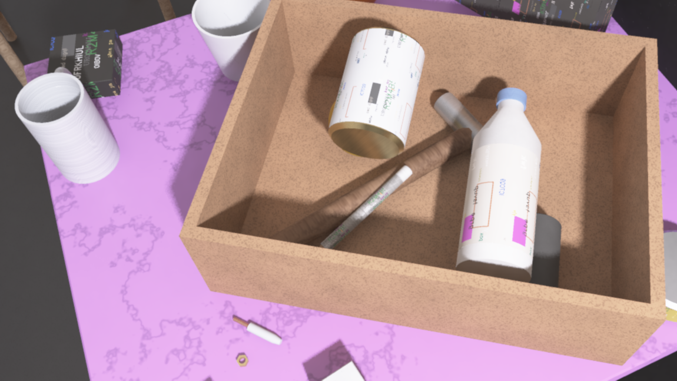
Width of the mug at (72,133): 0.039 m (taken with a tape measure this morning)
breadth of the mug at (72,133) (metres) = 0.039
